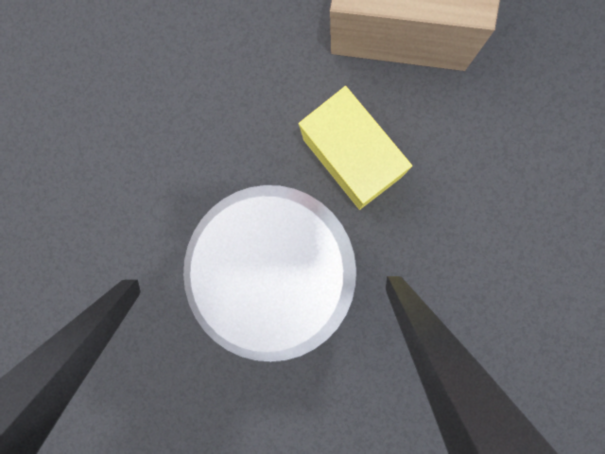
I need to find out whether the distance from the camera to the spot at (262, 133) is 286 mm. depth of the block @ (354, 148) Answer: Approximately 200 mm.
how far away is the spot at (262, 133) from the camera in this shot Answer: I'd estimate 240 mm.
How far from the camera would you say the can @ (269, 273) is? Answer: Roughly 99 mm.
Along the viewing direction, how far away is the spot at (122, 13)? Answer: The camera is 257 mm from the spot at (122, 13).
